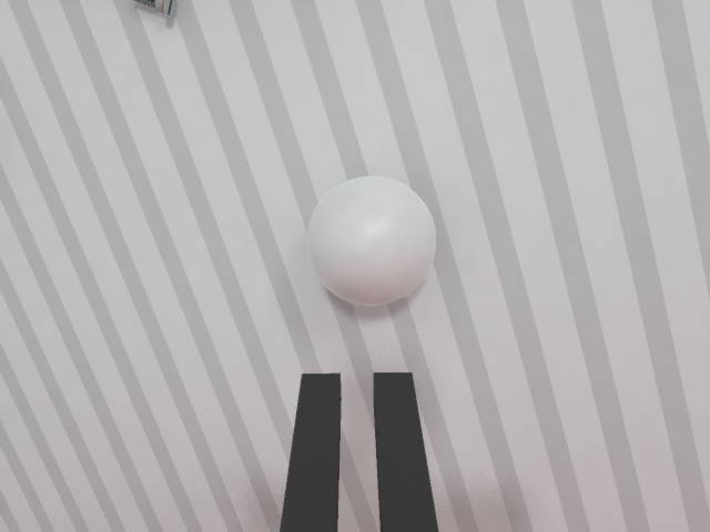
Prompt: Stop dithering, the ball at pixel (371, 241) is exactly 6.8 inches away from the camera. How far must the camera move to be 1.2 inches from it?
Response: 5.6 inches

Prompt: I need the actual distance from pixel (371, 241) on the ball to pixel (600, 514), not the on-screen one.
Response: 7.8 inches

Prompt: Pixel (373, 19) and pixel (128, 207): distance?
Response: 6.4 inches

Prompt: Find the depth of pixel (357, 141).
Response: 8.7 inches

